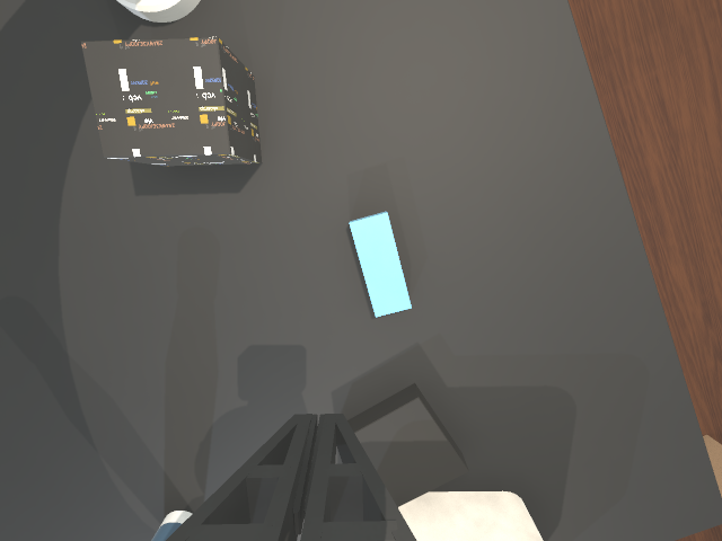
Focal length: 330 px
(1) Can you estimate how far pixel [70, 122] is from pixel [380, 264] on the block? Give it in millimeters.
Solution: ~314 millimeters
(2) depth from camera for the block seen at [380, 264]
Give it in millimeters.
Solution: ~313 millimeters
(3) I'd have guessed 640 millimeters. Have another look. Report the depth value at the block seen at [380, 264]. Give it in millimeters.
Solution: ~313 millimeters
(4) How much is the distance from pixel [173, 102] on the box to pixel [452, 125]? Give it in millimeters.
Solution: ~227 millimeters
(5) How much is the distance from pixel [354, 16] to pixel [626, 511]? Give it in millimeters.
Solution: ~618 millimeters
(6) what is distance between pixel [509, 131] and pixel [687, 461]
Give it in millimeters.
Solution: ~435 millimeters
